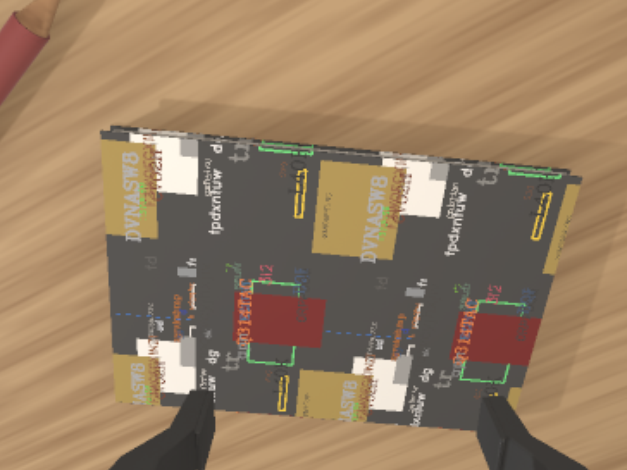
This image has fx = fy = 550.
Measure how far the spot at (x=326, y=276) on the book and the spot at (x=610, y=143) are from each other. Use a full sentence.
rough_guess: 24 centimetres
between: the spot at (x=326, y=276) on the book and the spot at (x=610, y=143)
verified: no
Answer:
Measured in 3D, the distance from the spot at (x=326, y=276) on the book to the spot at (x=610, y=143) is 13.3 centimetres.
